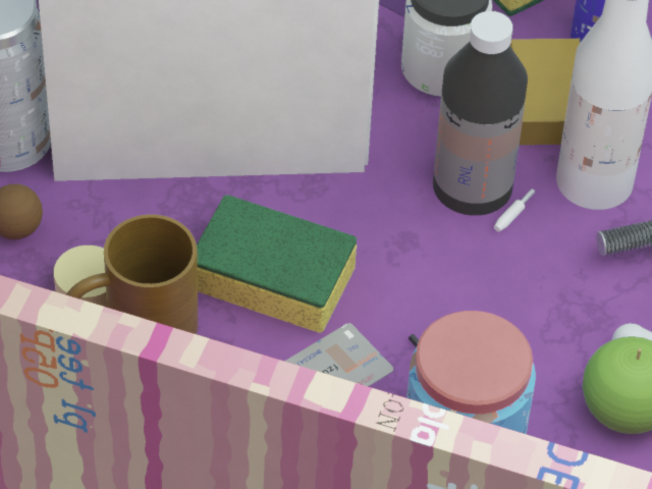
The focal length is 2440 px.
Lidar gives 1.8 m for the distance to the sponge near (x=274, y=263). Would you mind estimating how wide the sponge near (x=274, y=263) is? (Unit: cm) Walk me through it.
Distance from the camera = 180.0 cm (as stated)
Edges: (257, 310), (289, 215)
Size in pixels = √((289 - 257)² + (310 - 215)²) = 100 px
Actual size = distance from the camera × size in pixels / focal length = 180.0 × 100 / 2440 = 7.4 cm
